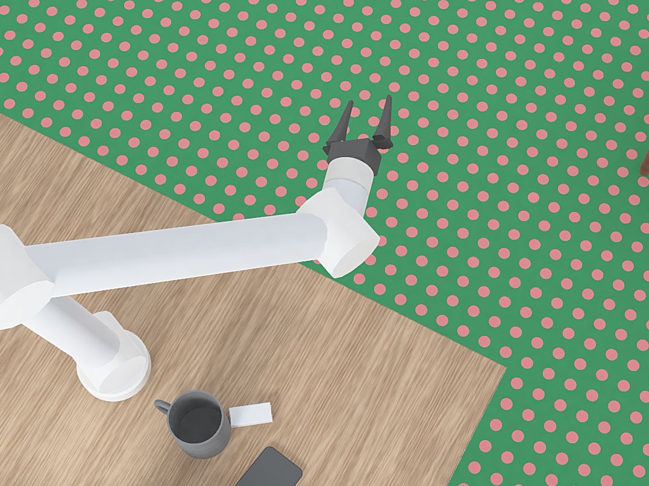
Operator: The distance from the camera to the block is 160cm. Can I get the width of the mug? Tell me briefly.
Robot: 7cm
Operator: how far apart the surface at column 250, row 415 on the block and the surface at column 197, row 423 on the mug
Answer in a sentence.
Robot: I get 7cm.
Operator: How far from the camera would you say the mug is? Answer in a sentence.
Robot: That's 160cm.
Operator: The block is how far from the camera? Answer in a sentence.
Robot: That's 160cm.
